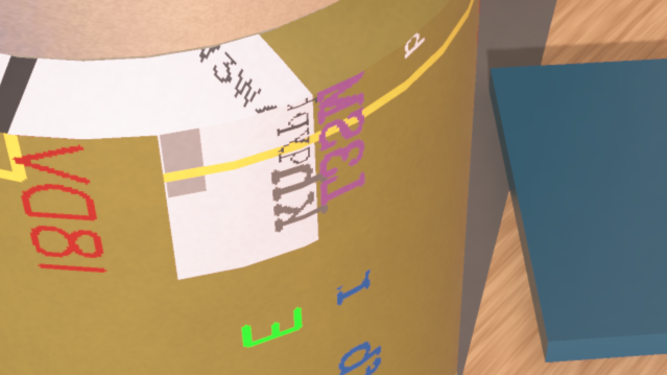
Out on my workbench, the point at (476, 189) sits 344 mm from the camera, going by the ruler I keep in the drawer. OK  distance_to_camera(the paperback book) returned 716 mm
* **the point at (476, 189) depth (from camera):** 344 mm
